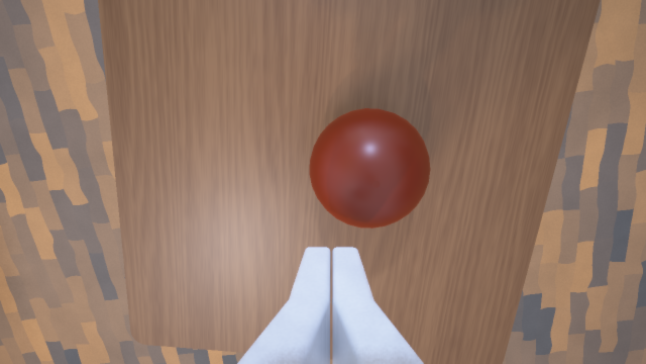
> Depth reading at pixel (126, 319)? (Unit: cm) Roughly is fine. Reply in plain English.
It's about 21 centimeters away.
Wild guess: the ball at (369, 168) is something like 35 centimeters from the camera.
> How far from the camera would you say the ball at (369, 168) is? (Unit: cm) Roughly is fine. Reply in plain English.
I'd say 13 centimeters.
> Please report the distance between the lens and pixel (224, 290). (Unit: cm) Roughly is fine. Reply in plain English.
I'd estimate 21 centimeters.
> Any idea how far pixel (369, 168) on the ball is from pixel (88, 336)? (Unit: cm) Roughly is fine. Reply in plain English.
Somewhere around 23 centimeters.
